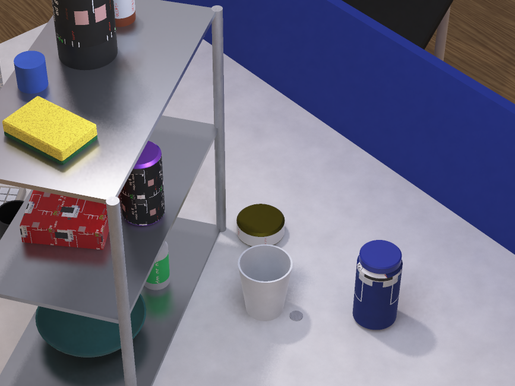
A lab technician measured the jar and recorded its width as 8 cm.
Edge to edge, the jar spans 8 cm.
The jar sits 226 cm from the camera.
